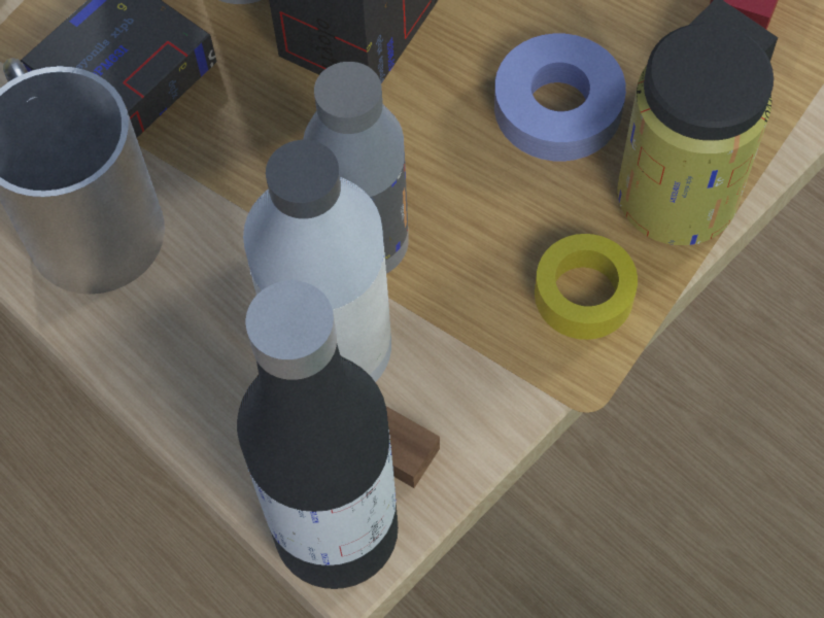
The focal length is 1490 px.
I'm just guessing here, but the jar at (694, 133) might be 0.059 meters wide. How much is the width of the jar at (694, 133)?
Approx. 0.061 meters.

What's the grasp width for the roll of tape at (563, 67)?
Approx. 0.069 meters.

